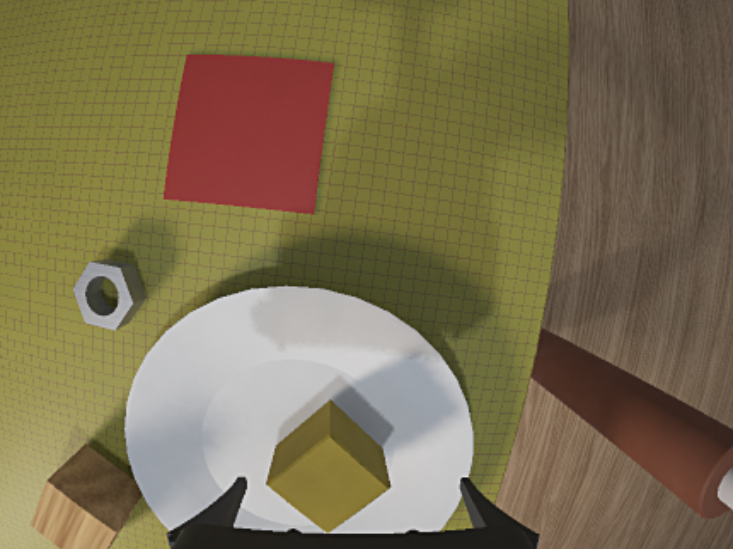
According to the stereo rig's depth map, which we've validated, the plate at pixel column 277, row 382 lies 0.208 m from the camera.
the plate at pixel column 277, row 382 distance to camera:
0.208 m
